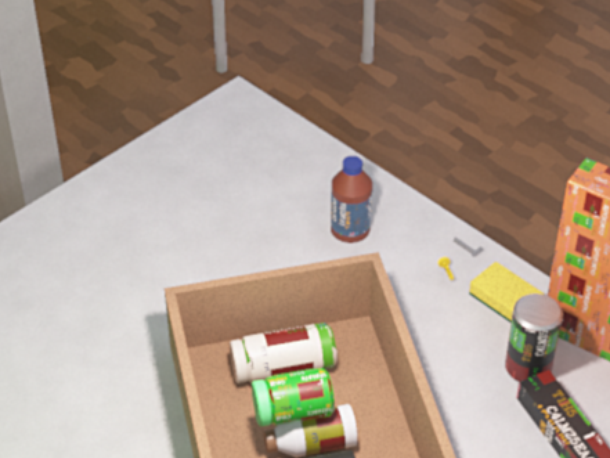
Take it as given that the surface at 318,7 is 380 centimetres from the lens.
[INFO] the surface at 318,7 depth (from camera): 380 centimetres
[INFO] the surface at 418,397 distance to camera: 178 centimetres
